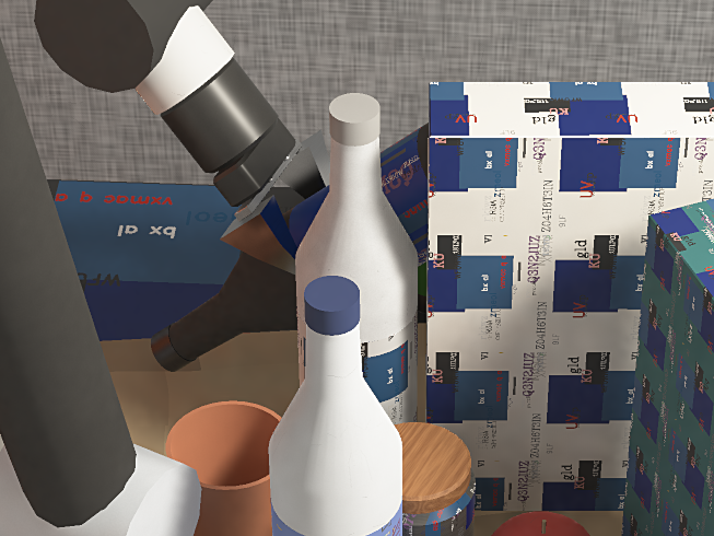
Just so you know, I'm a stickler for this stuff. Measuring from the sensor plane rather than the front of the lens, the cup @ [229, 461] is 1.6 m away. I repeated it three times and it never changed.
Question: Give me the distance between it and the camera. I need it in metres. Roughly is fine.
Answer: 1.6 m.

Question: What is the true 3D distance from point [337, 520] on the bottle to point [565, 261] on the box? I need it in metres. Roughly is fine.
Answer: About 0.2 m.

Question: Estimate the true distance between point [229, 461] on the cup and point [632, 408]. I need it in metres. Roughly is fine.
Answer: About 0.3 m.

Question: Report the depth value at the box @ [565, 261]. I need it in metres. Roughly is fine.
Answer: About 1.5 m.

